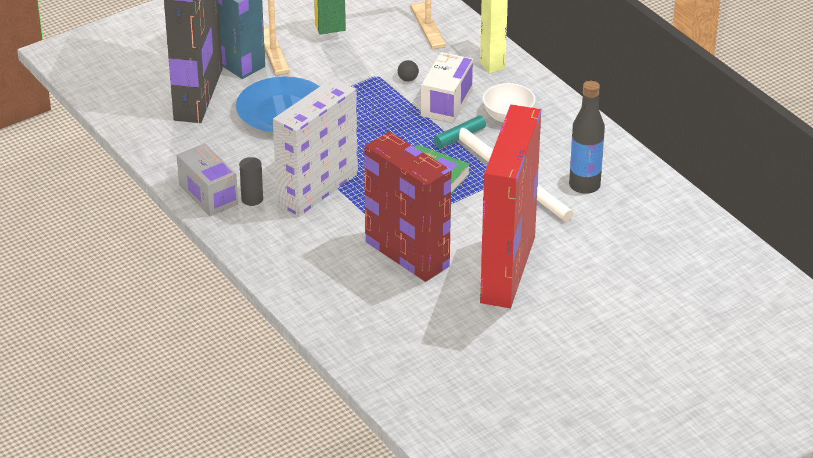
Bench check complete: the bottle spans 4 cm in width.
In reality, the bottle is 4 cm wide.
